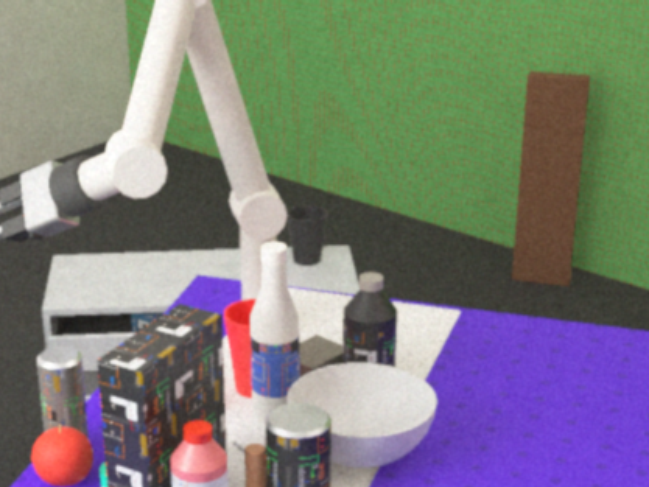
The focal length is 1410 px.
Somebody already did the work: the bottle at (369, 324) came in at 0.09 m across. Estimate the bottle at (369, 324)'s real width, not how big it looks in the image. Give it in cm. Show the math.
Actual size = 9.0 cm (given)
No estimate is needed, so the answer is 9.0 cm.
